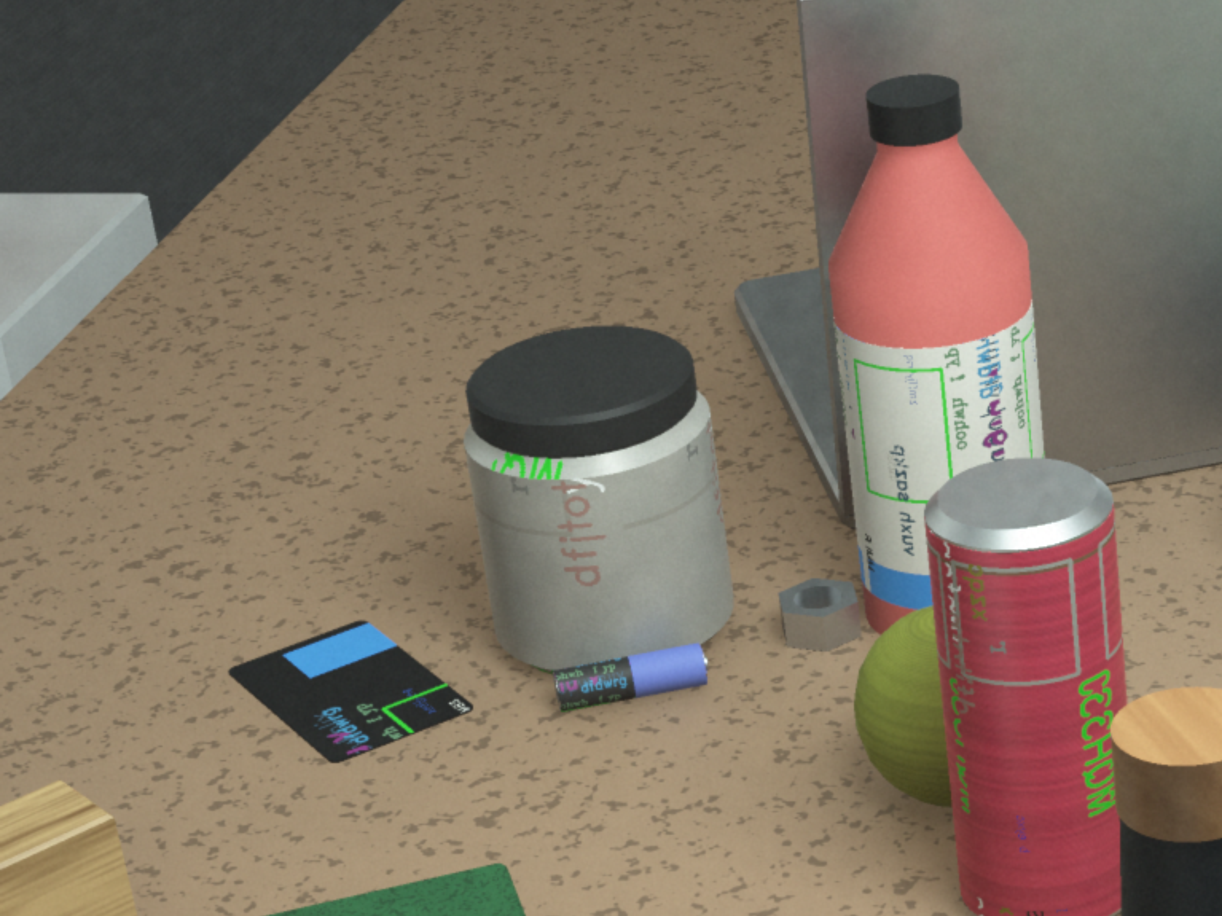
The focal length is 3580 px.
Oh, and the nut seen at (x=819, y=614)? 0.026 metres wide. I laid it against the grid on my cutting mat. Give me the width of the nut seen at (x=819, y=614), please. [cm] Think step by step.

Physical size = 2.6 cm (from the question)
There's nothing to calculate: the width is 2.6 cm.
